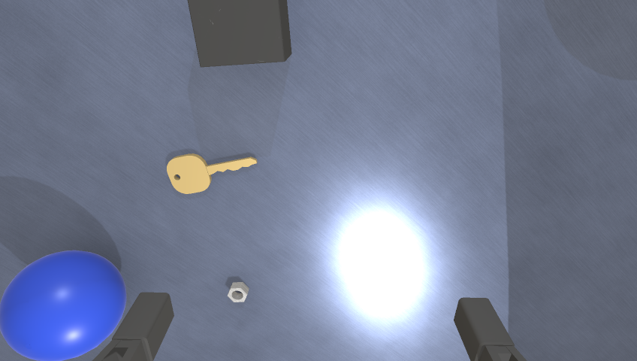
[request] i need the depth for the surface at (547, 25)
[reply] 19 cm
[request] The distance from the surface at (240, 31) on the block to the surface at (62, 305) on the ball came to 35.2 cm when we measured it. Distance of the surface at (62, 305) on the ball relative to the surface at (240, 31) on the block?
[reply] 35.2 cm
